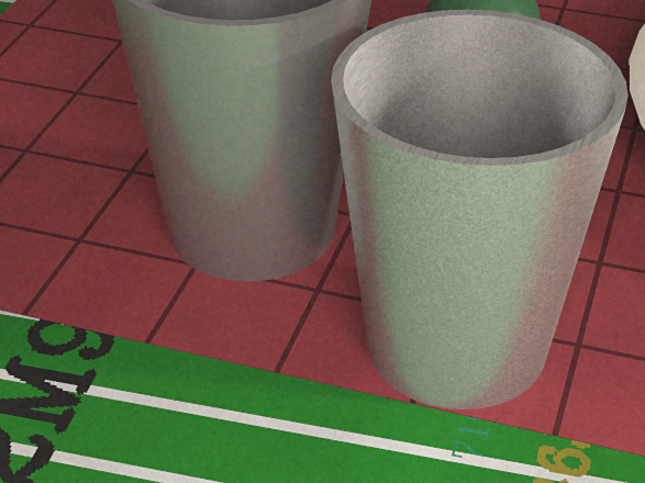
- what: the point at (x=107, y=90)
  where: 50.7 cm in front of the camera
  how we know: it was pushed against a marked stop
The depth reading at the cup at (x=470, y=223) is 32.7 cm.
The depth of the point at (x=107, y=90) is 50.7 cm.
